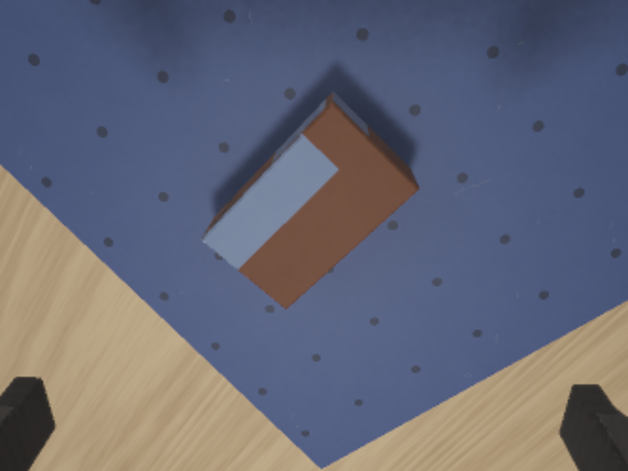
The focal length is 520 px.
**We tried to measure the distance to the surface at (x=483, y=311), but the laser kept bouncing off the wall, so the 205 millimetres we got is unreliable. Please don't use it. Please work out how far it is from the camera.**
219 millimetres

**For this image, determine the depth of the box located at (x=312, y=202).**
177 millimetres

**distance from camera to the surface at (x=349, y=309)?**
221 millimetres

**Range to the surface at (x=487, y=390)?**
236 millimetres

